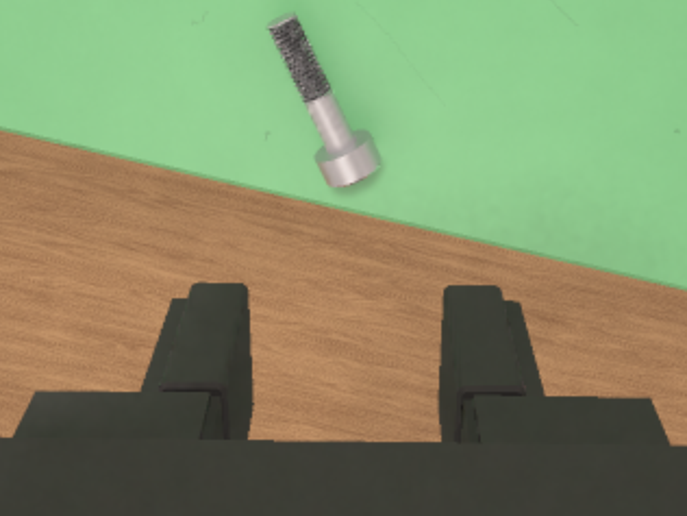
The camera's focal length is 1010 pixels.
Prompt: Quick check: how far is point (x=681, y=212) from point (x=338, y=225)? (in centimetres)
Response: ~96.8 cm

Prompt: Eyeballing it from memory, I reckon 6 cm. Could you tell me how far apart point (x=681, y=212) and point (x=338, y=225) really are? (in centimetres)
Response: It comes to 96.8 cm.

